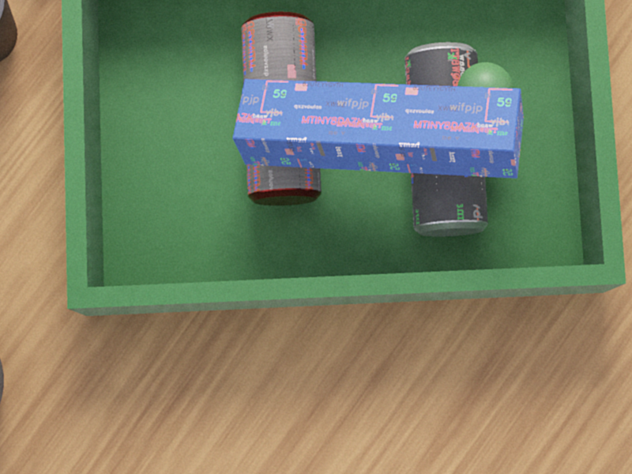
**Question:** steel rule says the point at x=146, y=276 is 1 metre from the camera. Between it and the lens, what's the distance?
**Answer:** 1 metre

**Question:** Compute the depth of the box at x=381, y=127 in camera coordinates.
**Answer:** 0.896 metres

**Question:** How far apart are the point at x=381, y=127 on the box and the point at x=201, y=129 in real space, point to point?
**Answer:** 0.174 metres

